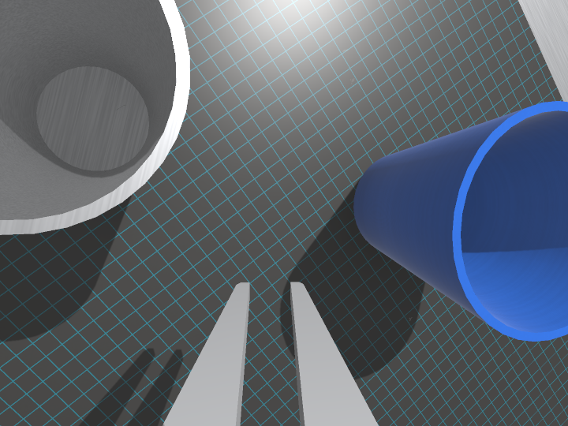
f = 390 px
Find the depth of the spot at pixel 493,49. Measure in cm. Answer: 22 centimetres
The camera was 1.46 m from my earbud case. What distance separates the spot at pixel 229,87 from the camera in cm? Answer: 18.2 centimetres
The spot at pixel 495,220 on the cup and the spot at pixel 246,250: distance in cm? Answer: 12.1 centimetres
